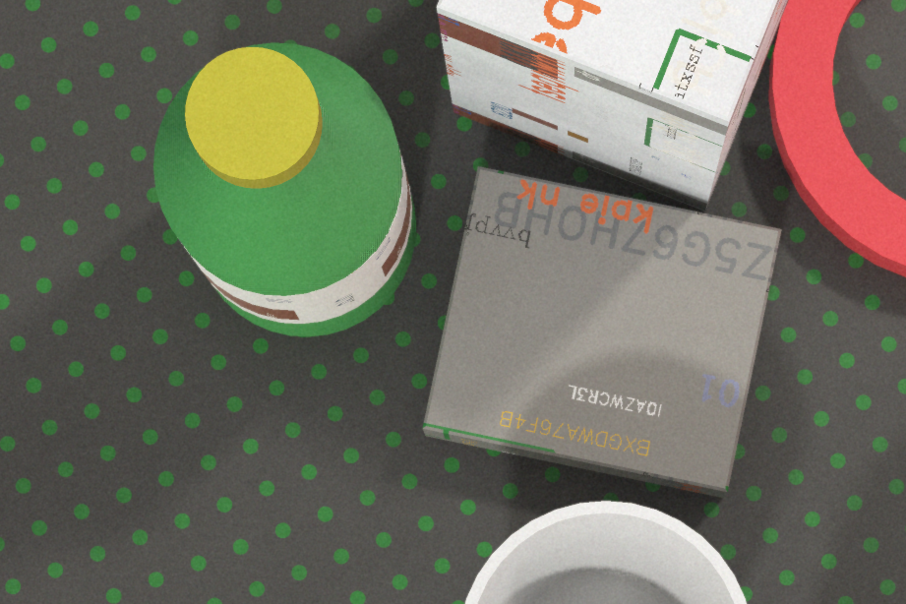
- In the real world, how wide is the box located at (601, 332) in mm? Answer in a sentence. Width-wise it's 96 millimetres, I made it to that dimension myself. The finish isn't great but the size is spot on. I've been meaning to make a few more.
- For the box located at (601, 332), the width is 96 millimetres.
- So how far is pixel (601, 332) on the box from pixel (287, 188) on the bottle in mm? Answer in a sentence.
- The 3D distance between pixel (601, 332) on the box and pixel (287, 188) on the bottle comes to 217 millimetres.
